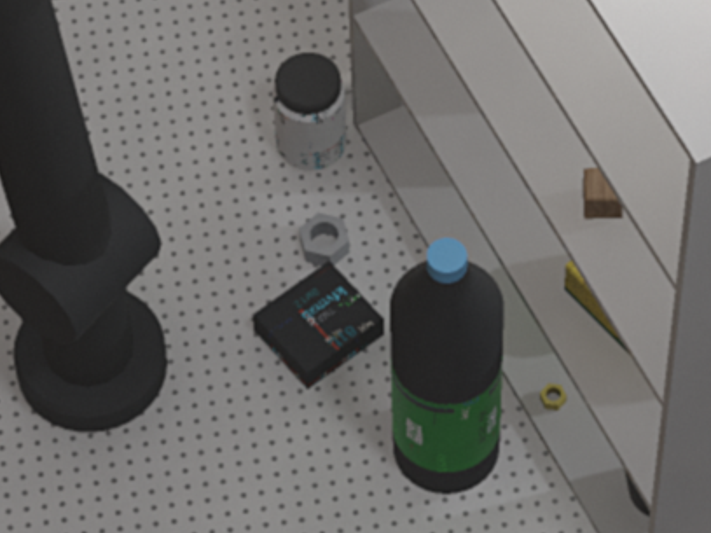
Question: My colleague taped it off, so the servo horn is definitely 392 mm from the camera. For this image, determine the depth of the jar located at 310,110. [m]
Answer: Approximately 3.03 m.

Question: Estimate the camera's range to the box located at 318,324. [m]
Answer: Approximately 3.01 m.

